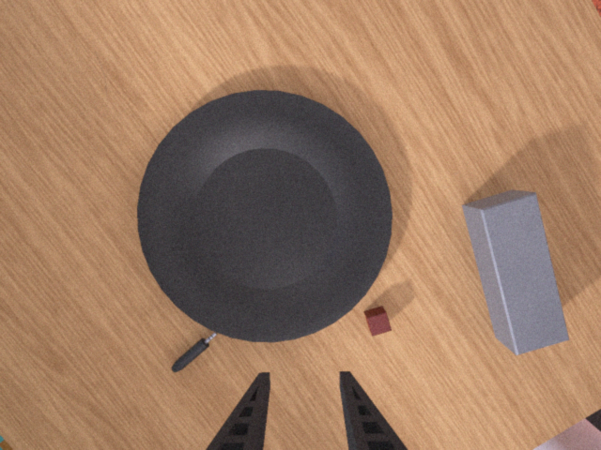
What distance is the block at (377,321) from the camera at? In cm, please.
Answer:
The block at (377,321) has a depth from the camera of 36.2 cm.
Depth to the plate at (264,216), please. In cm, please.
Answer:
The camera sees the plate at (264,216) at a depth of 36.1 cm.
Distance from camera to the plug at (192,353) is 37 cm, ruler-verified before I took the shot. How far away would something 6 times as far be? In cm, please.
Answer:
That would be 222 cm.
